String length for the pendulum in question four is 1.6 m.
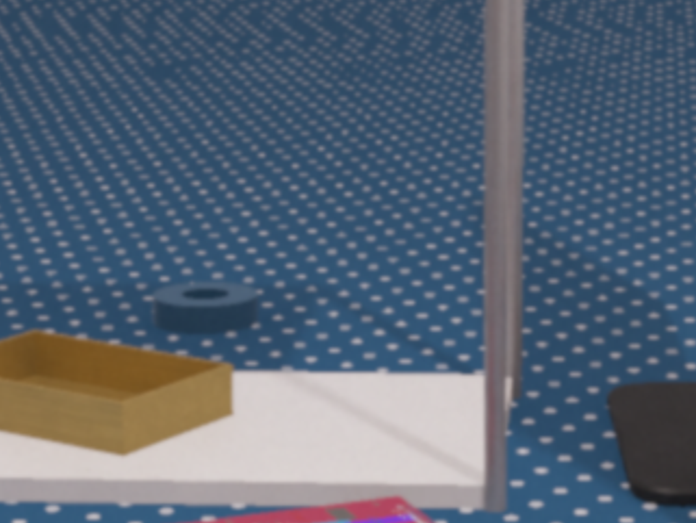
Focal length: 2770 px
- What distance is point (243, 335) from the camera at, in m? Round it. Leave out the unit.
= 1.8
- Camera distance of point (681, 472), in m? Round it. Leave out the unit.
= 1.5
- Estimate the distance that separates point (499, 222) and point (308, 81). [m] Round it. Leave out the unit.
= 1.5
